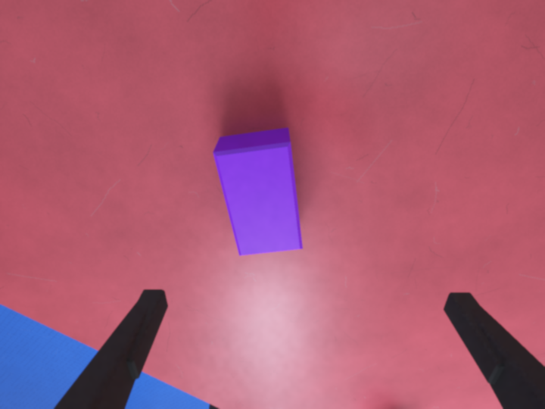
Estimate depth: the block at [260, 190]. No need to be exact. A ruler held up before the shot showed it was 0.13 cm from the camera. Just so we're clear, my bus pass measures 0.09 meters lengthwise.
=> That 0.13 cm doesn't fit this picture. I'd estimate 0.13 meters.
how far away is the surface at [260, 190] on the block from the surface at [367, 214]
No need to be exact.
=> 0.07 meters
